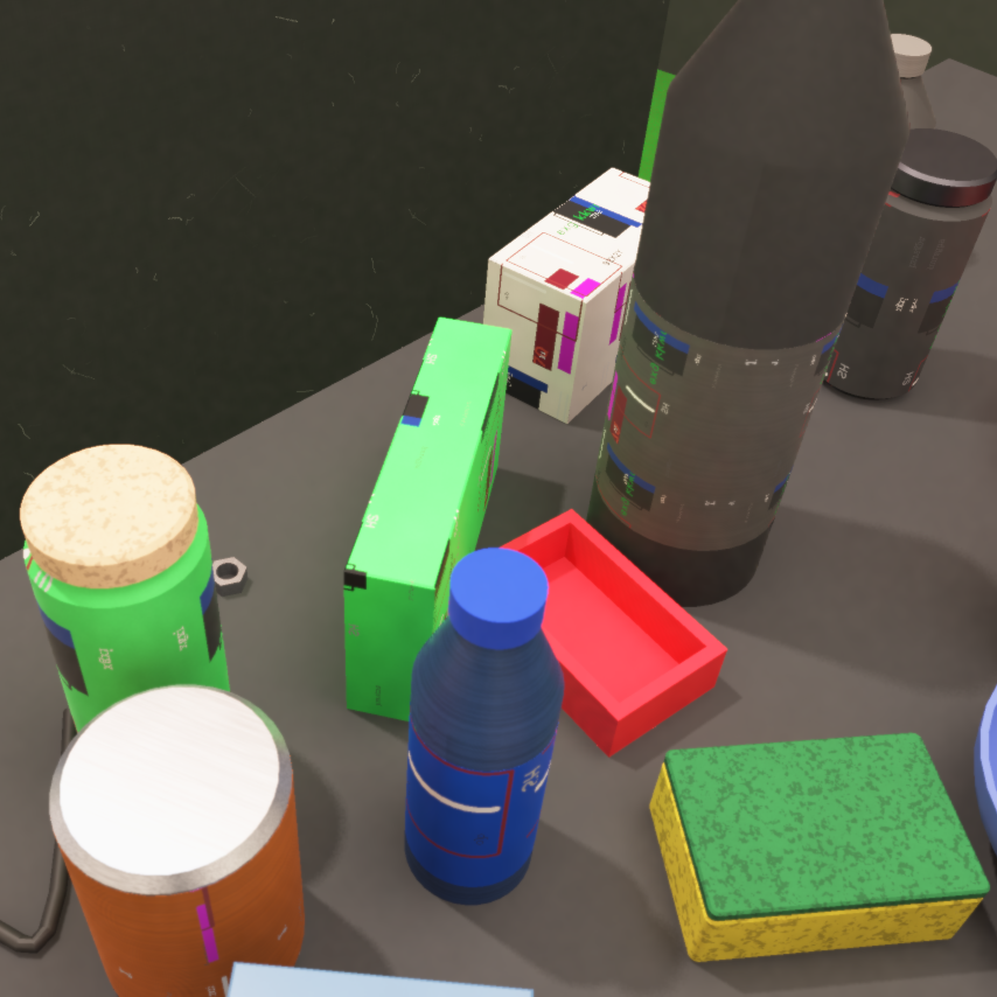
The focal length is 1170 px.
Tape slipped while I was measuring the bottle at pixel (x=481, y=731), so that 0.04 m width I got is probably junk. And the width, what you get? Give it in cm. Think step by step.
Depth ≈ 38.7 cm
Edge pixels: (409, 722), (556, 729)
Size in the image = √((556 − 409)² + (729 − 722)²) = 147 px
Actual size = depth × size in the image / focal length = 38.7 × 147 / 1170 = 4.9 cm
